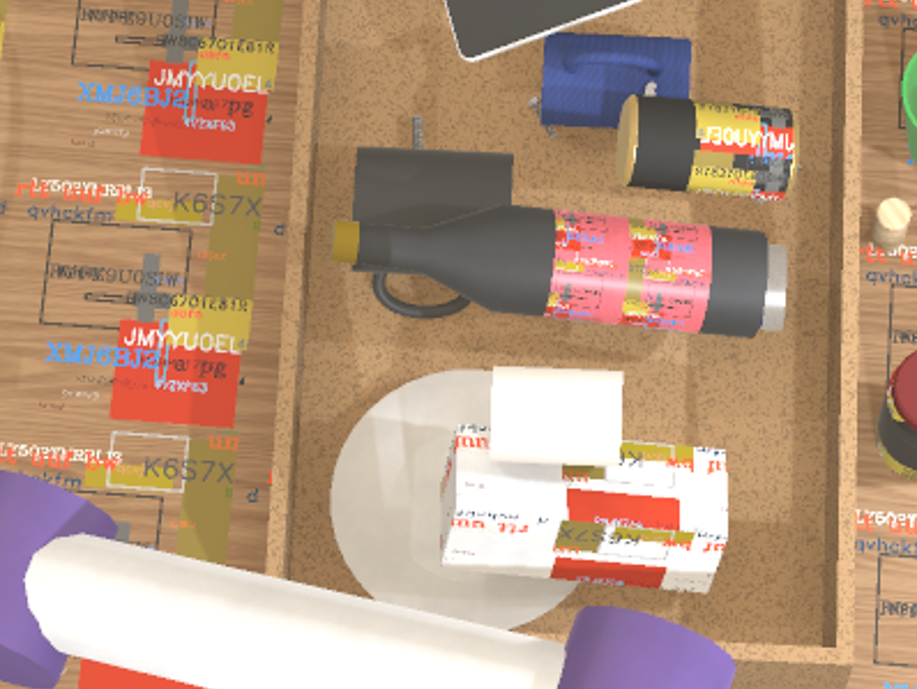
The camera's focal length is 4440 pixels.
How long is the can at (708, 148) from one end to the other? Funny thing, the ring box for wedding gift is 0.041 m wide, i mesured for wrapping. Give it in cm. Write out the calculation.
Depth ≈ 314.1 cm
Endpoints: (617, 139), (798, 155)
Apparent span = √((798 - 617)² + (155 - 139)²) = 182 px
Actual span = depth · apparent span / focal length = 314.1 · 182 / 4440 = 12.9 cm
